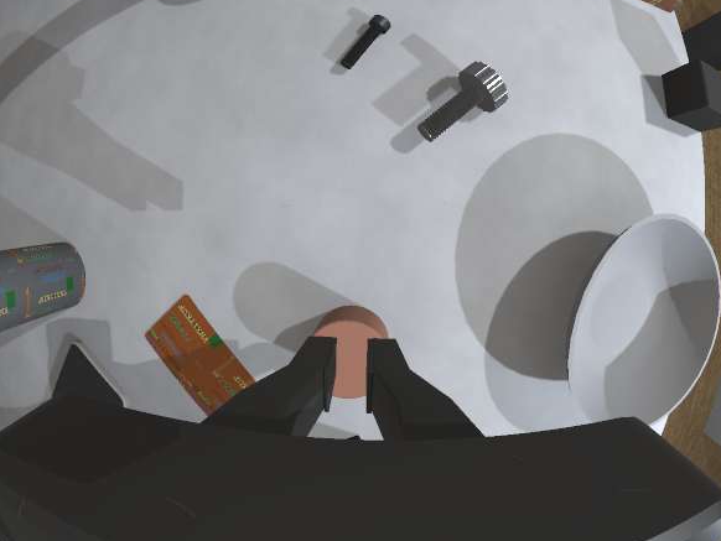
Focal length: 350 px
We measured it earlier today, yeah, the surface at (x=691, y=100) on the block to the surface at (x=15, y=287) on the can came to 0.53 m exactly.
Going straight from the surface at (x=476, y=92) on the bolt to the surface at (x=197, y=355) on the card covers 0.273 m.
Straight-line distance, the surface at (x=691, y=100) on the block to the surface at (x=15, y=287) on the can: 0.53 m.
